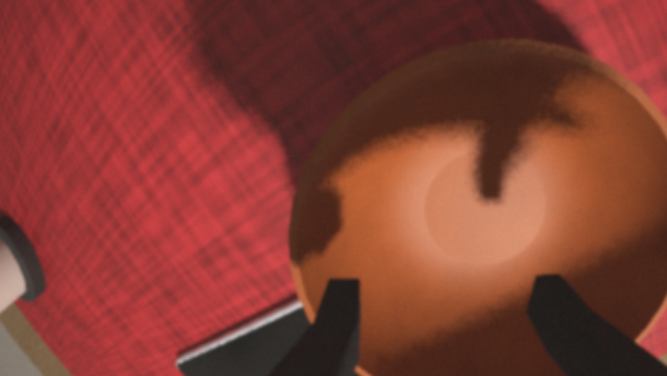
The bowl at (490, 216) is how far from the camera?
14.7 cm
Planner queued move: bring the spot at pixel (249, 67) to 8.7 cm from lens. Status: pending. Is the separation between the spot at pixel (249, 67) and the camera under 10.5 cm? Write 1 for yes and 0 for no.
0
